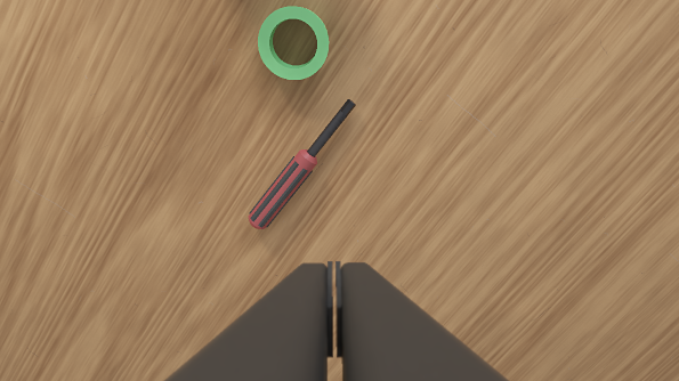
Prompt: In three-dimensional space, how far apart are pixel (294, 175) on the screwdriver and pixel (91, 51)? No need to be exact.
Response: ~0.17m

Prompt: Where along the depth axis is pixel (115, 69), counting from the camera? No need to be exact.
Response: ~0.33m

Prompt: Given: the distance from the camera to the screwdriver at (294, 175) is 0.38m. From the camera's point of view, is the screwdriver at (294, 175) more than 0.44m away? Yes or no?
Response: no

